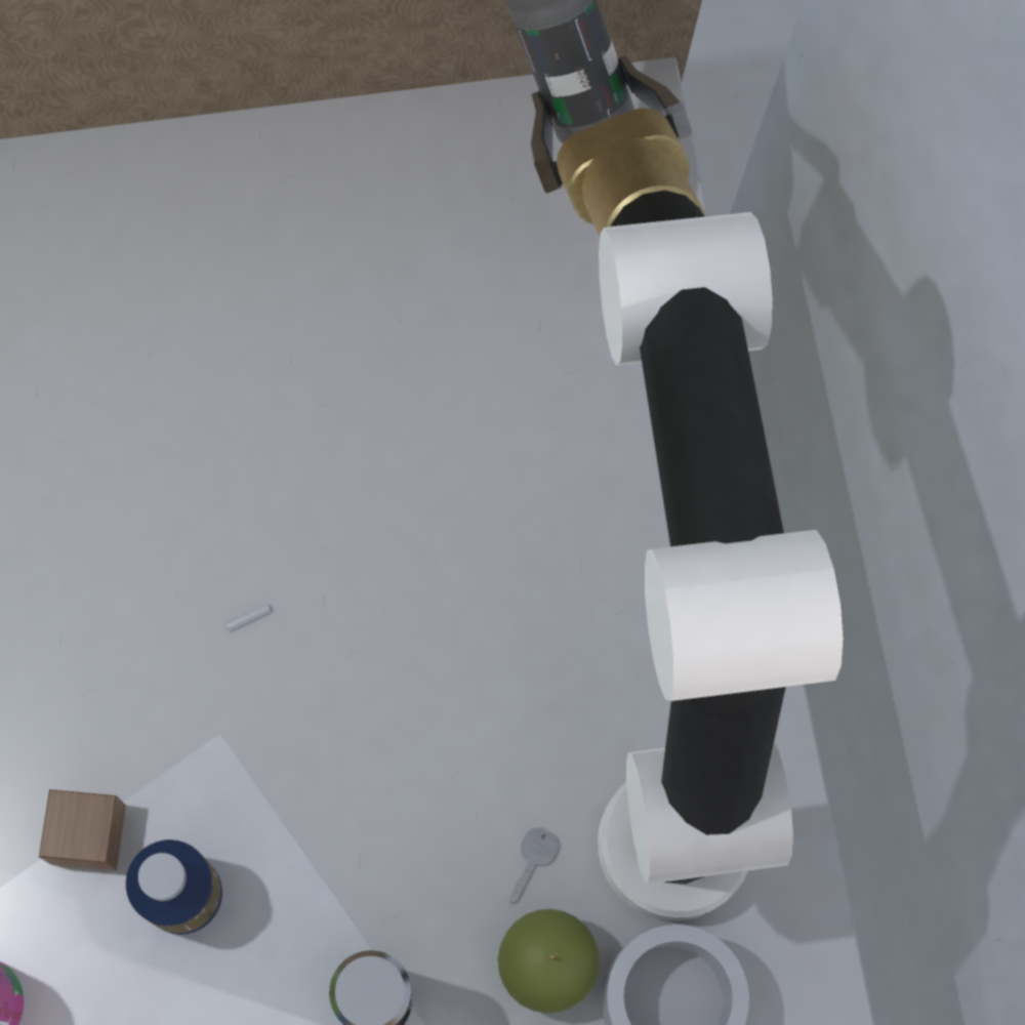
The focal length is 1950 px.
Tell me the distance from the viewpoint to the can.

127 cm

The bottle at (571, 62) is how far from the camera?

140 cm

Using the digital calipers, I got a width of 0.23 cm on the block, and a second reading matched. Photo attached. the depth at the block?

137 cm

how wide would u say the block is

That 0.23 cm doesn't fit this picture. I'd estimate 5 cm.

